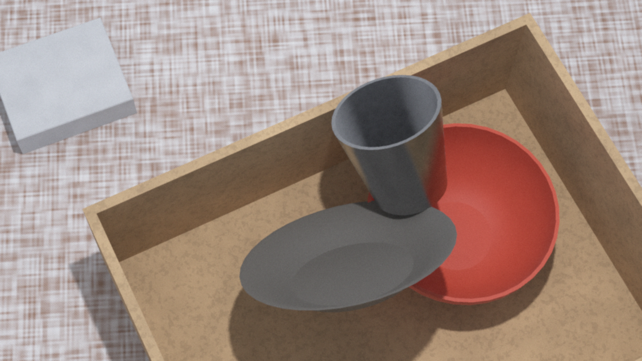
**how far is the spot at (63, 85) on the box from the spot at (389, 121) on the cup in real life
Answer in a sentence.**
Between the spot at (389, 121) on the cup and the spot at (63, 85) on the box, the distance is 300 millimeters.

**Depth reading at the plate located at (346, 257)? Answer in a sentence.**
Seen from the camera, the plate located at (346, 257) lies at a depth of 1020 millimeters.

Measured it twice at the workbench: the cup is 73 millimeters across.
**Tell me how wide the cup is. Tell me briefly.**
The true width of the cup is 73 millimeters.

